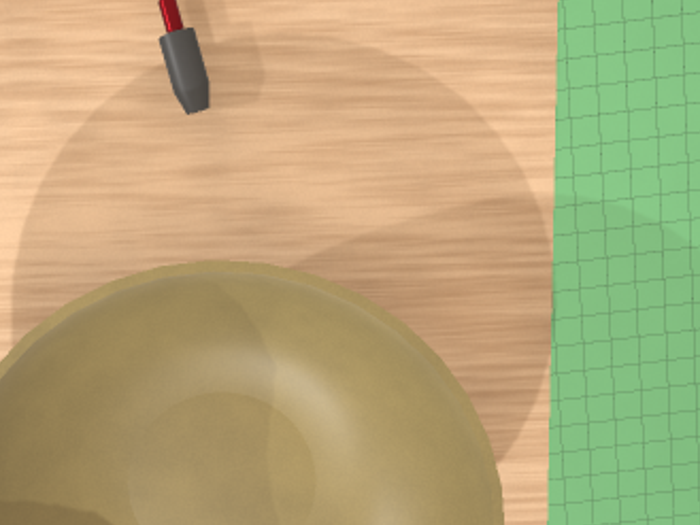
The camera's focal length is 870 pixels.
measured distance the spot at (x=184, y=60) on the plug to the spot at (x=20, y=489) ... 139 mm
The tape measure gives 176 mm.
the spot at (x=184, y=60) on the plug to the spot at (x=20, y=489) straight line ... 176 mm
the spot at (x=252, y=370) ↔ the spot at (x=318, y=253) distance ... 54 mm
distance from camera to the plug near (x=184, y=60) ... 325 mm
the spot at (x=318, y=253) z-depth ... 354 mm
